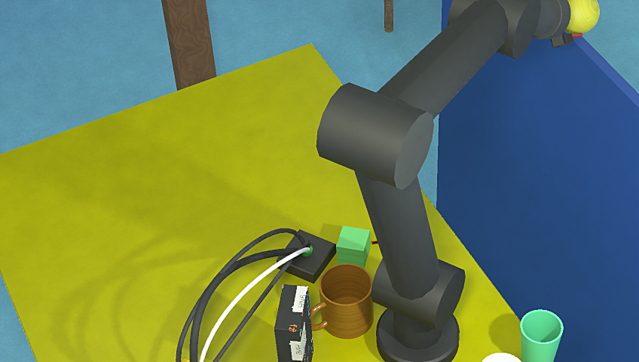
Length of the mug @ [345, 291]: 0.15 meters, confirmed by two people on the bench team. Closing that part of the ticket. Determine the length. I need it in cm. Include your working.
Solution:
Actual span = 15.0 cm, as given
No estimate is needed, so the answer is 15.0 cm.
